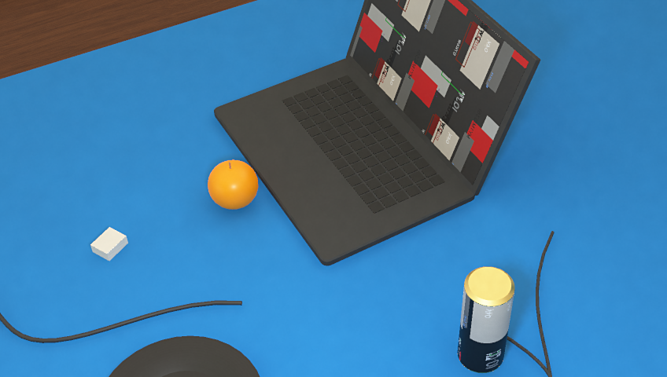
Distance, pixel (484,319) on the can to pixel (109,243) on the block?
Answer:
49.9cm
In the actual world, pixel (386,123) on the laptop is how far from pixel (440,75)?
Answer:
11.5cm
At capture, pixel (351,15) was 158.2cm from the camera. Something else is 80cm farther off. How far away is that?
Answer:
238.2cm
